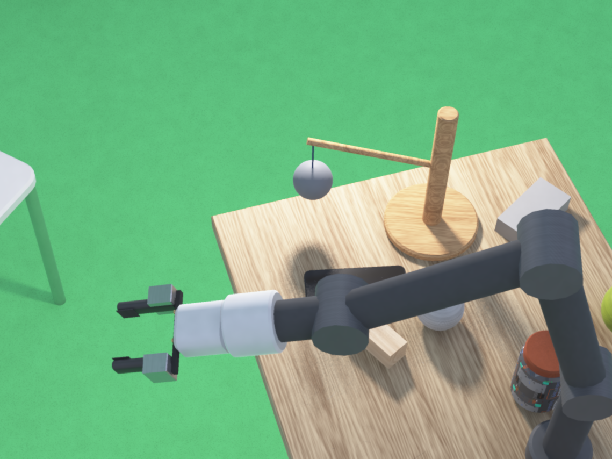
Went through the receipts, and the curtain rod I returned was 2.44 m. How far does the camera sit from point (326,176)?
1.62 m

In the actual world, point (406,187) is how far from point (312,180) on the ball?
0.2 m

